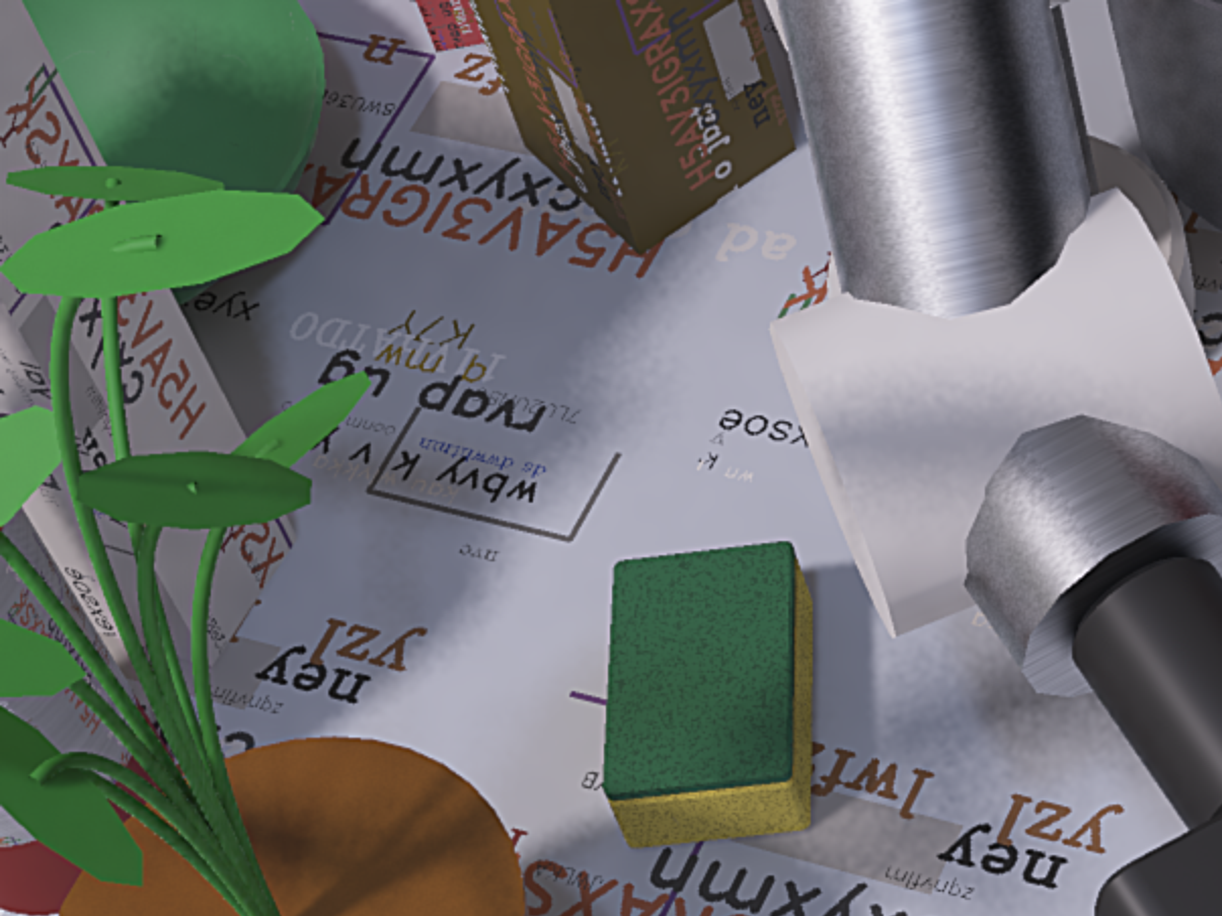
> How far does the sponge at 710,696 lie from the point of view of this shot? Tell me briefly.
The sponge at 710,696 sits 1.156 metres from the camera.
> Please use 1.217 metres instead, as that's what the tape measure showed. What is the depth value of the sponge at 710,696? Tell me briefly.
Along the camera's viewing axis, the sponge at 710,696 is 1.217 metres out.
